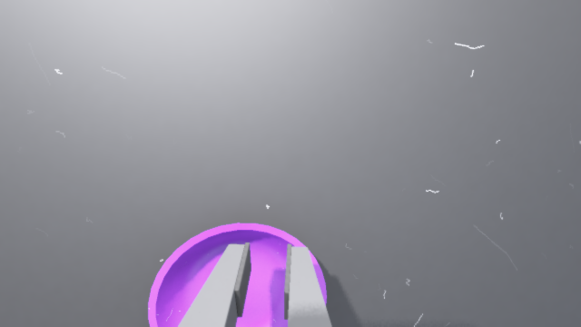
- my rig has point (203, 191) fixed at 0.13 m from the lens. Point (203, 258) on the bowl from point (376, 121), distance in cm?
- 10.1 centimeters
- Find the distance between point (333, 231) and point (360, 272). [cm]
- 2.8 centimeters
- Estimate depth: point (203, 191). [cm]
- 13 centimeters
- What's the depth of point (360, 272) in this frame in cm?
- 15 centimeters
